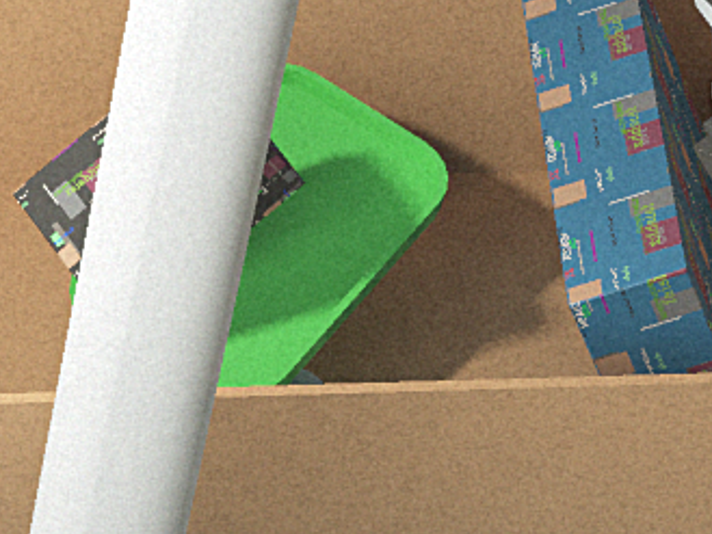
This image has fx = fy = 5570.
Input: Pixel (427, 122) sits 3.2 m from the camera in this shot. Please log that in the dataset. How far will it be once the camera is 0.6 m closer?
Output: 2.6 m
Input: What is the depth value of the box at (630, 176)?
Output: 2.93 m
